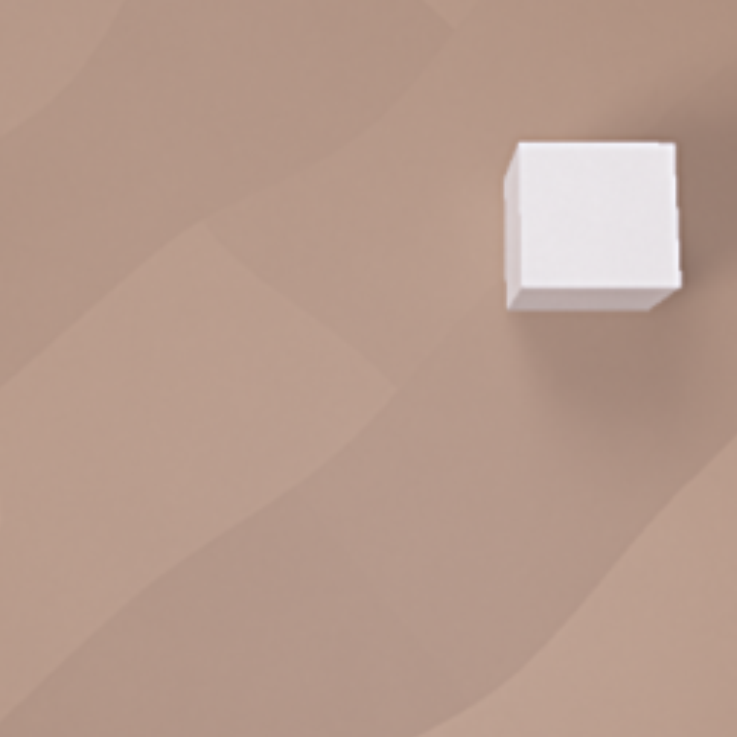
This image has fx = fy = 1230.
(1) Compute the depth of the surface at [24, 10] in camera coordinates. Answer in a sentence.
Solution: That's 9.2 in.
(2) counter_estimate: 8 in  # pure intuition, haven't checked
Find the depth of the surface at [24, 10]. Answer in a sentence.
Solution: It's 9.2 in away.
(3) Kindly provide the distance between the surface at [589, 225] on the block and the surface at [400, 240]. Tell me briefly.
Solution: Around 1.6 in.
